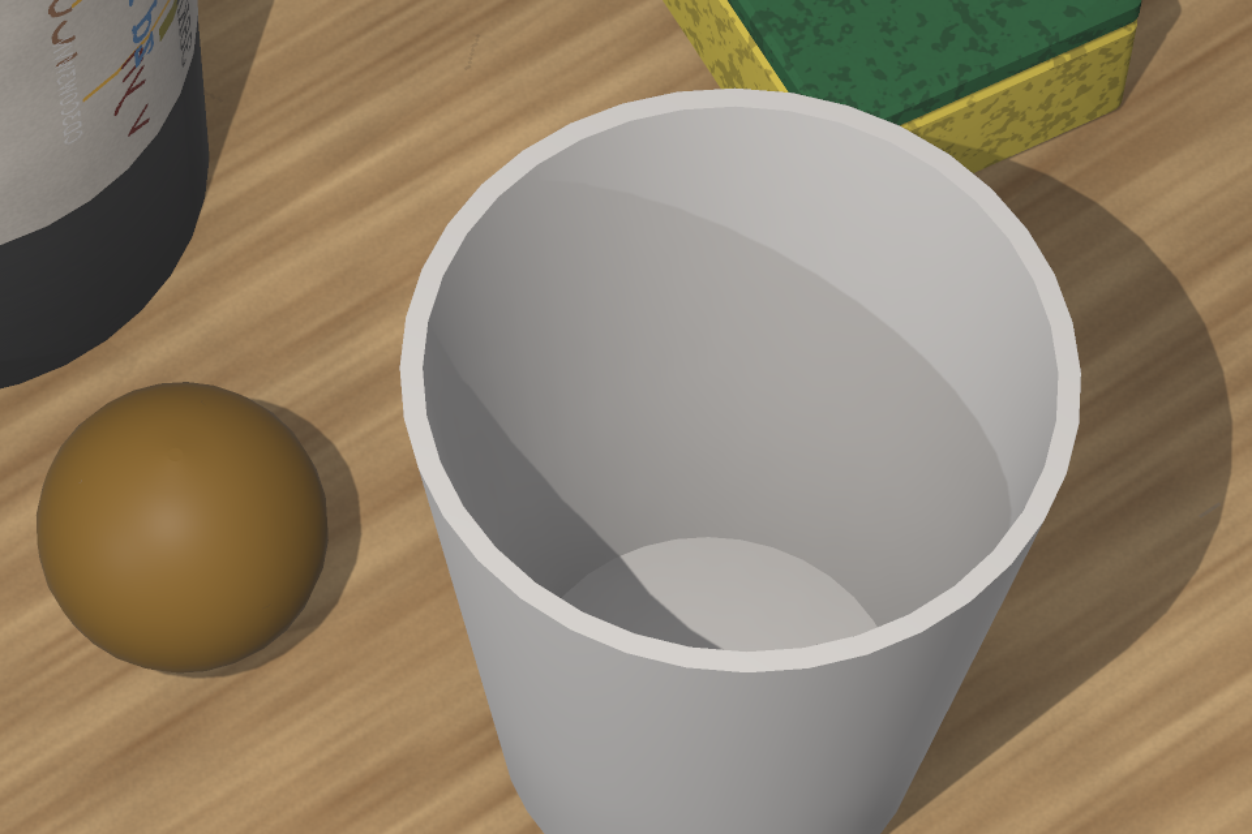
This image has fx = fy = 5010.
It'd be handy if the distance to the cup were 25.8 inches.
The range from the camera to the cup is 29.2 inches.
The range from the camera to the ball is 28.2 inches.
